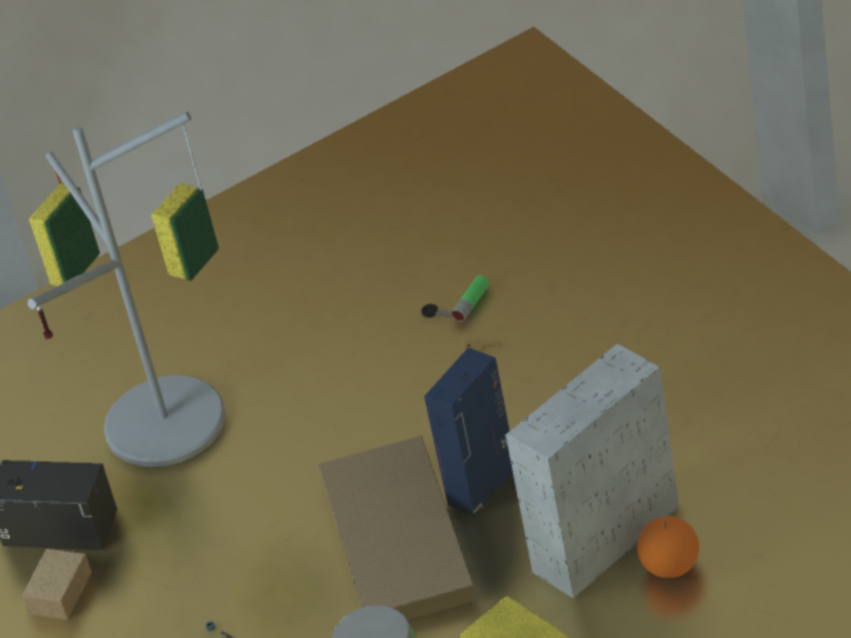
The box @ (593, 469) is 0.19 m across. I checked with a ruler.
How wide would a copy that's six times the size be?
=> 1.14 m.
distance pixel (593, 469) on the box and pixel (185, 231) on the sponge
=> 0.51 m.
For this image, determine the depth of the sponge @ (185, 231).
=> 3.2 m.
